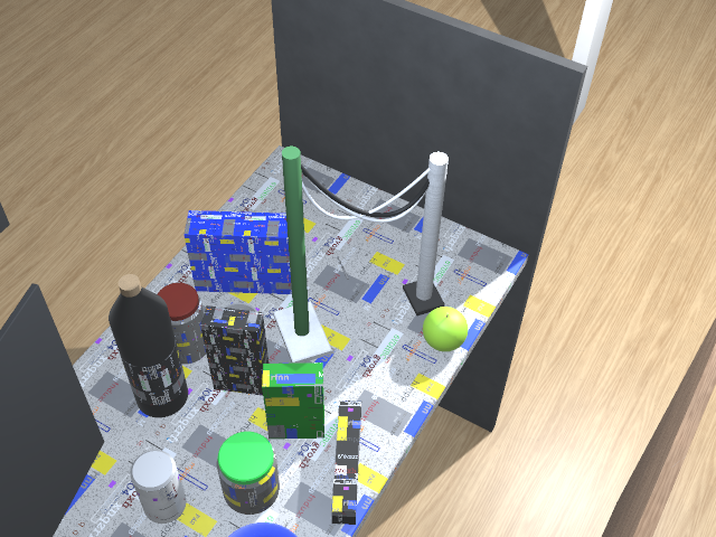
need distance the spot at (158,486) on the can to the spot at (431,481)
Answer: 1.06m
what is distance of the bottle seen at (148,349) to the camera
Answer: 1.38m
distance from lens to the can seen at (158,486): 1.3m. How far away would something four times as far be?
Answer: 5.2m
